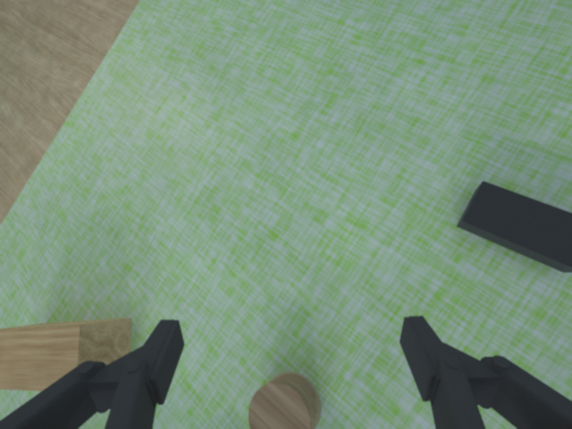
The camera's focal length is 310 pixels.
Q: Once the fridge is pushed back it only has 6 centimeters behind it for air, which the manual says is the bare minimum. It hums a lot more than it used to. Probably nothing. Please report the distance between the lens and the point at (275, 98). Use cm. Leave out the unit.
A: 24.6
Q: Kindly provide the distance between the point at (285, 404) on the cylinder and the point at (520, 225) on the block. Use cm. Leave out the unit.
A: 15.8
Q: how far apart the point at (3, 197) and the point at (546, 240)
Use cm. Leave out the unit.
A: 184.6
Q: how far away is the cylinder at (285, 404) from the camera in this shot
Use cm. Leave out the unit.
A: 17.7
